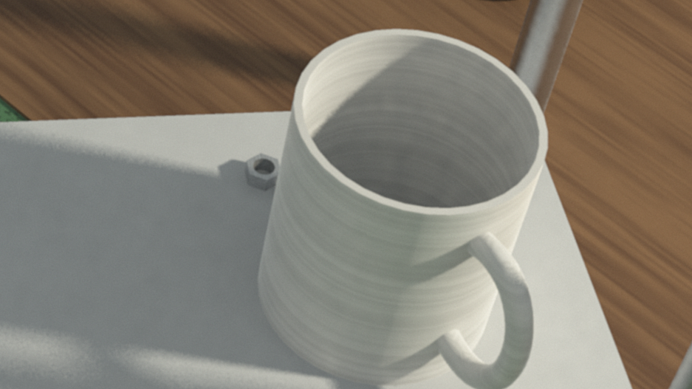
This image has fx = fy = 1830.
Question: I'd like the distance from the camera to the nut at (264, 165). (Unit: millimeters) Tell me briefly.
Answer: The depth is 735mm.

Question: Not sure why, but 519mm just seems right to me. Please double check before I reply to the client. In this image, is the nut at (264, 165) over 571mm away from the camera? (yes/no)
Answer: Yes

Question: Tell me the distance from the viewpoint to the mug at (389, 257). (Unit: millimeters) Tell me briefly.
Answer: I'd say 622mm.

